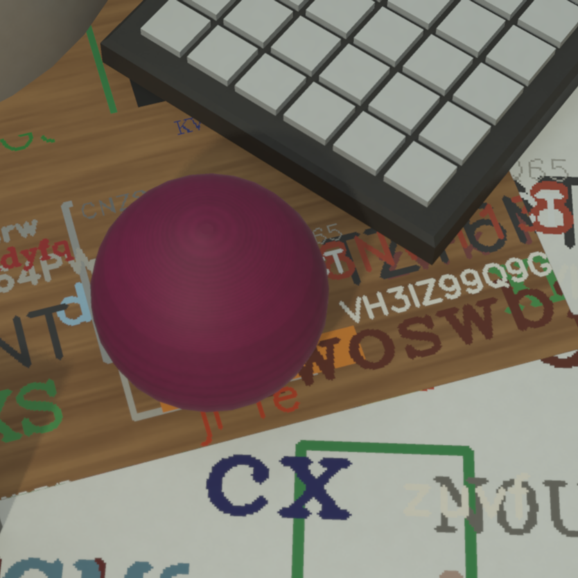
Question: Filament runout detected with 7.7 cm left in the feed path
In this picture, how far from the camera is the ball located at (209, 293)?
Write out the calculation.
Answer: Physical span ~ 6.5 cm
Edge pixels: (91, 301), (328, 284)
Apparent span = sqrt((328 - 91)**2 + (301 - 284)**2) = 238 px
Focal length ~ 1700 px
Distance from the camera = focal length * physical span / apparent span = 1700 * 6.5 / 238 = 46.4 cm
